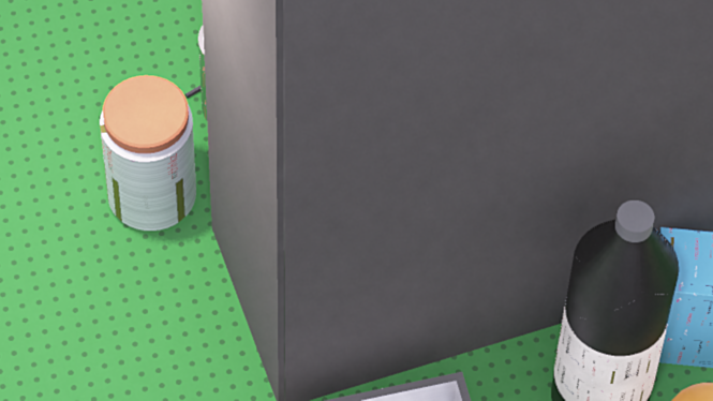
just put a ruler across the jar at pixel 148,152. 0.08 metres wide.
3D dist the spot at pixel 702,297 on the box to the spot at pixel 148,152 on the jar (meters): 0.5
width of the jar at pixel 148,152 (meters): 0.08
